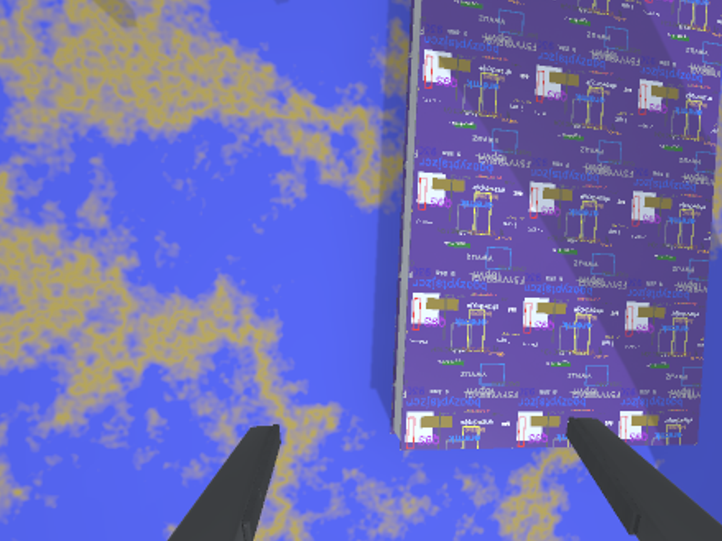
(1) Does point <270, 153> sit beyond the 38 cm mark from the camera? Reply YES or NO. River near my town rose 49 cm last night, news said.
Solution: NO
